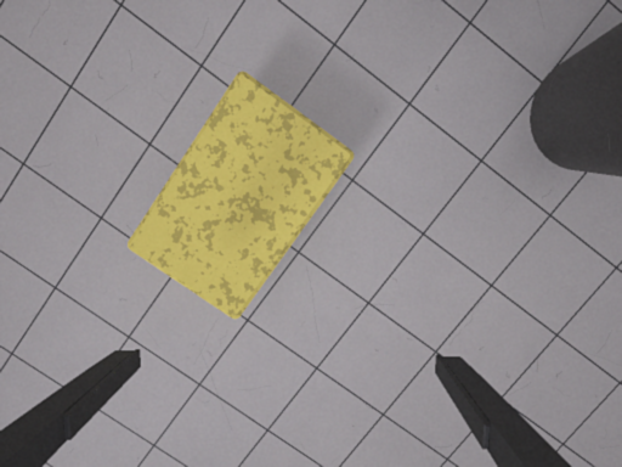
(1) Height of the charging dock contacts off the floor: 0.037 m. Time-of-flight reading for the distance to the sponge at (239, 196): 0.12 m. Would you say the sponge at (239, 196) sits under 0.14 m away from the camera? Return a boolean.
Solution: true
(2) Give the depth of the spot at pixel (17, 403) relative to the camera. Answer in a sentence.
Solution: The camera is 0.153 m from the spot at pixel (17, 403).
